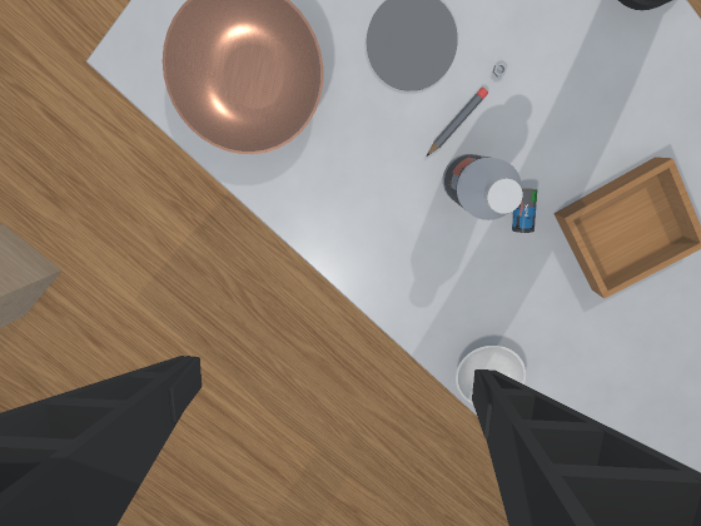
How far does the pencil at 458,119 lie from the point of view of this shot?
48.4 cm
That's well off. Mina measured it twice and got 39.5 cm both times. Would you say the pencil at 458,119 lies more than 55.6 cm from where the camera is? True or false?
false
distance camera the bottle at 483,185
31.1 cm
